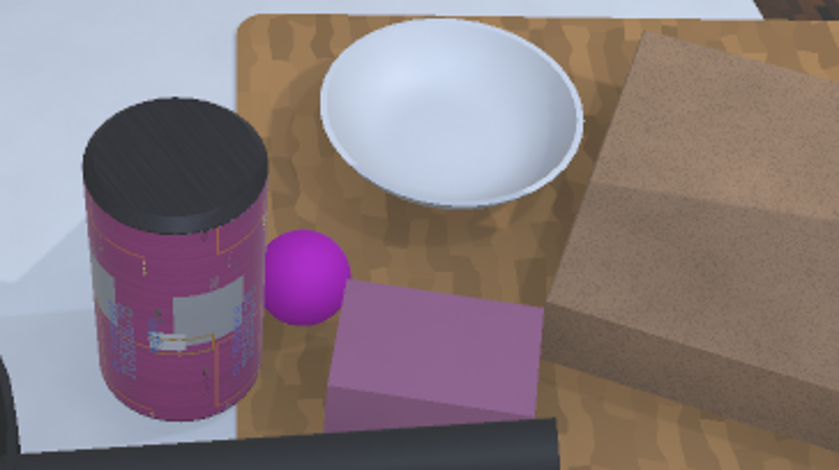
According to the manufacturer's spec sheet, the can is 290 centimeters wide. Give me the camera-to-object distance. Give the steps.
290 centimeters can't be right, so I'll go by the picture.
Real size ≈ 6.3 cm
Edges: (91, 259), (263, 259)
Size in the image = 263 - 91 = 172 px
Focal length ≈ 1690 px
Distance from the camera = focal length * real size / size in the image = 1690 * 6.3 / 172 = 61.9 cm
